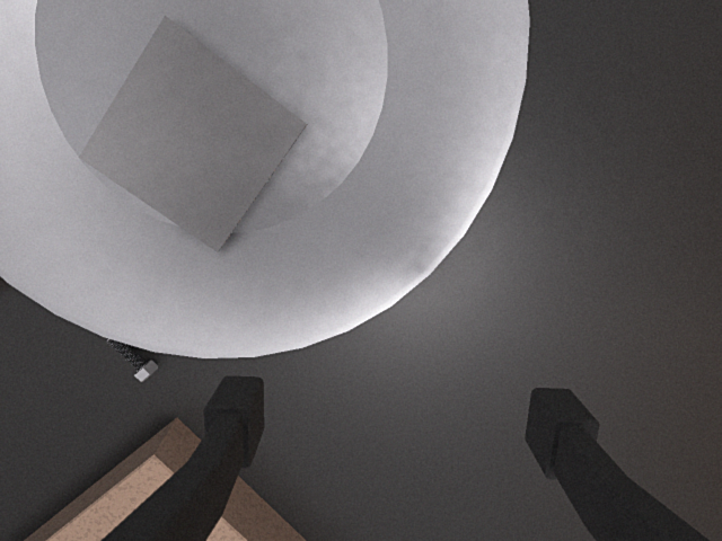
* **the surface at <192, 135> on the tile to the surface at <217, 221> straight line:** 3.4 centimetres
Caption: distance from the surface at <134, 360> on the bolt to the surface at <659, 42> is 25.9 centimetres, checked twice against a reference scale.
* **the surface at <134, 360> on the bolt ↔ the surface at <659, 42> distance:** 25.9 centimetres
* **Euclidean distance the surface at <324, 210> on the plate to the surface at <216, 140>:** 5.1 centimetres
